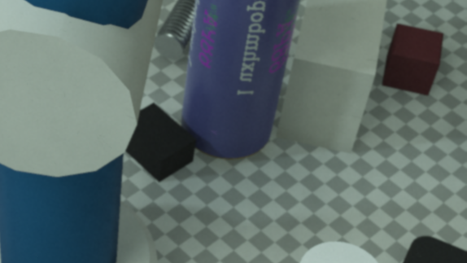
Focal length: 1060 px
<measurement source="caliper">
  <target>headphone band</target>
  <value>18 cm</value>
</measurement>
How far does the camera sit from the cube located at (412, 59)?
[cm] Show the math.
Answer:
True size ≈ 3.0 cm
Edge pixels: (387, 54), (438, 65)
Apparent size = √((438 - 387)² + (65 - 54)²) = 52 px
Distance from the camera = focal length · true size / apparent size = 1060 · 3.0 / 52 = 61.2 cm
